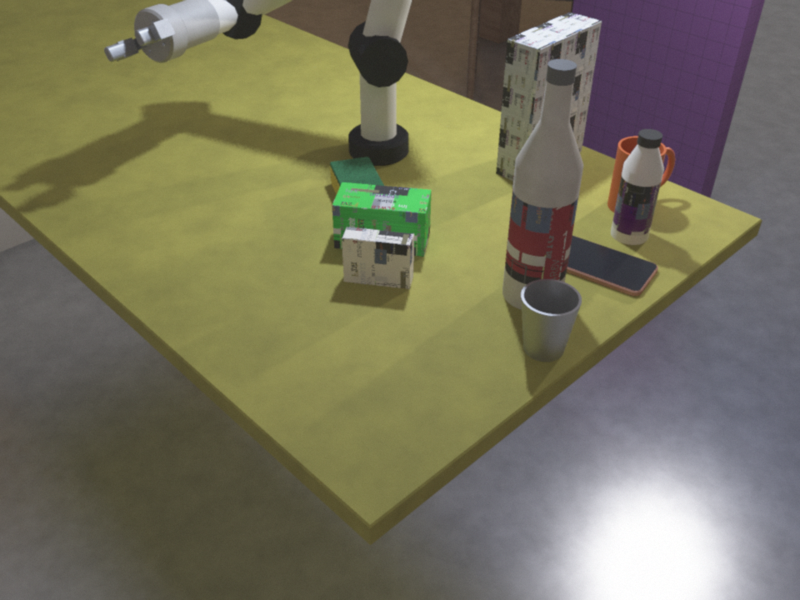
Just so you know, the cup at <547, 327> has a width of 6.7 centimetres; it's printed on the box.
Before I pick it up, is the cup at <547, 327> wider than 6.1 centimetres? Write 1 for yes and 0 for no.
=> 1
